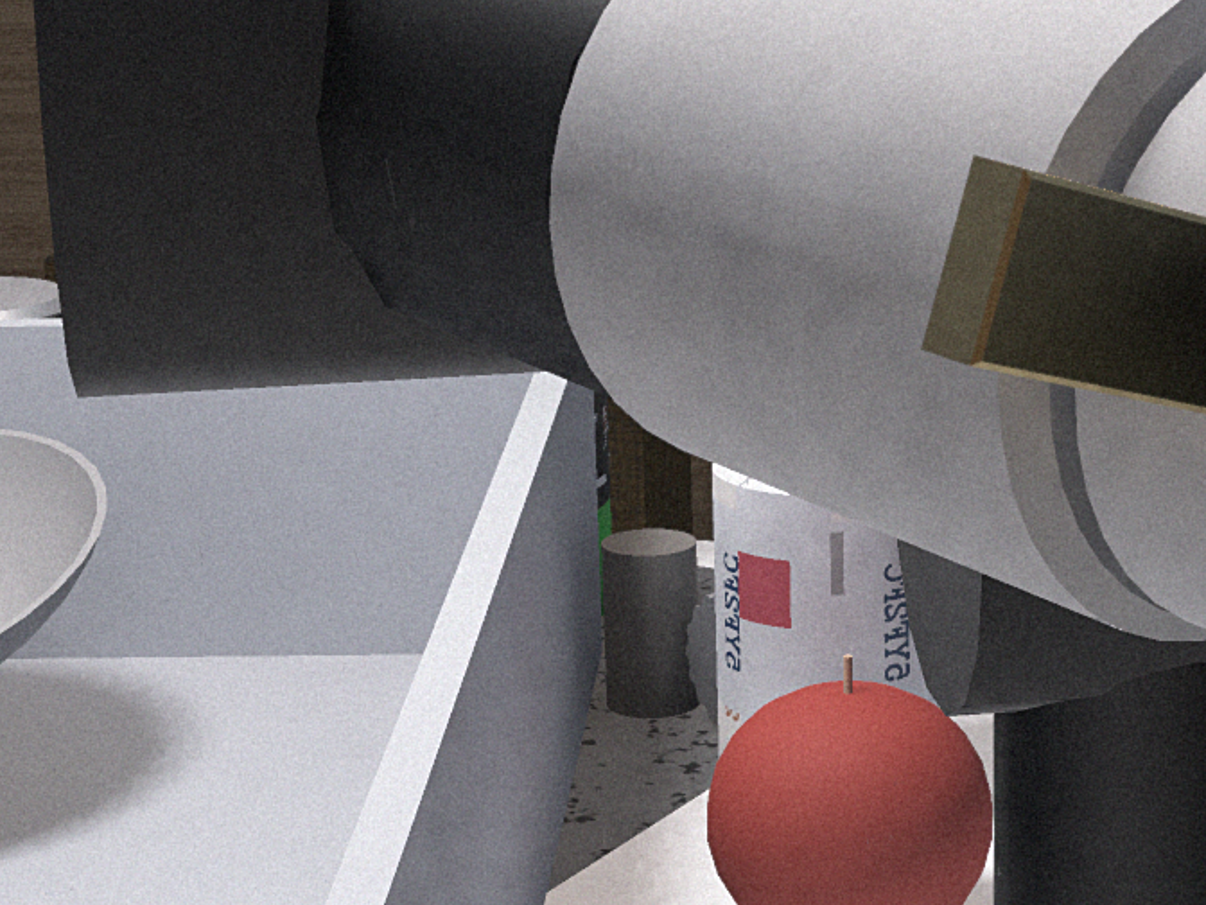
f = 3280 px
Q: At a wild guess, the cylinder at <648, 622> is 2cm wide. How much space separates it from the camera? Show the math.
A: Physical span ≈ 2.7 cm
Opposite edges: (606, 624), (689, 623)
Span in the image = √((689 - 606)² + (624 - 623)²) = 83 px
Depth = focal length × physical span / span in the image = 3280 × 2.7 / 83 = 106.7 cm
